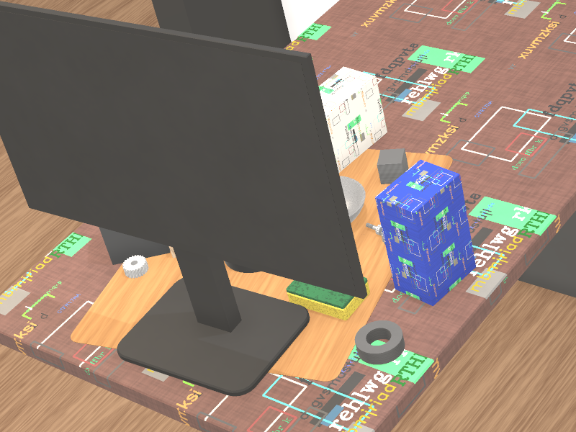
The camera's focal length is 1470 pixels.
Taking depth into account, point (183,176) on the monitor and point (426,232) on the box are 31 centimetres apart.
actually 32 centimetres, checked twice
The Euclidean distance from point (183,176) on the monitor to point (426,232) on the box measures 32 centimetres.
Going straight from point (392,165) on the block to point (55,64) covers 56 centimetres.
